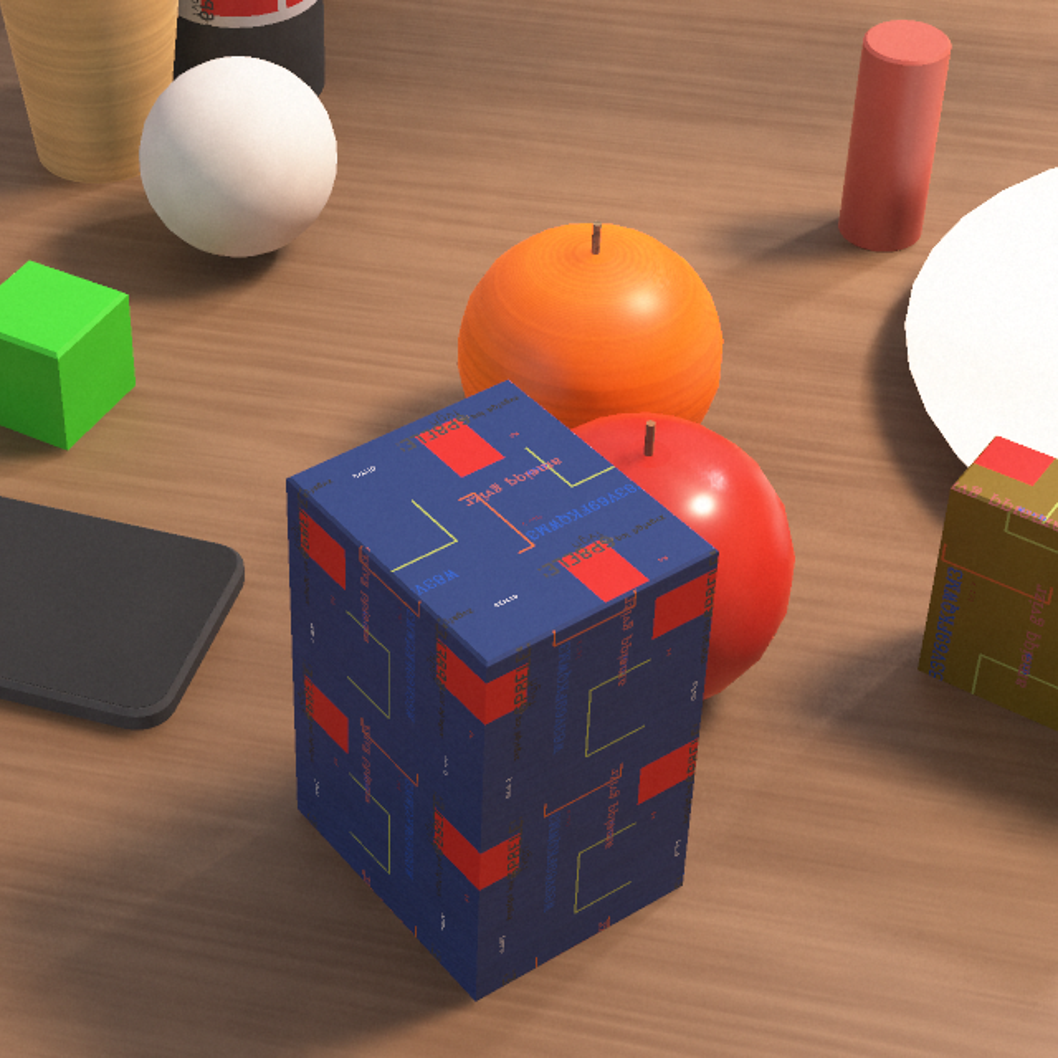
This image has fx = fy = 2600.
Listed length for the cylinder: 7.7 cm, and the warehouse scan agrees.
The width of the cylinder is 2.7 cm.
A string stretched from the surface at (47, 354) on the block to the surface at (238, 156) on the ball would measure 10.3 cm.
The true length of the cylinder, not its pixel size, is 7.7 cm.
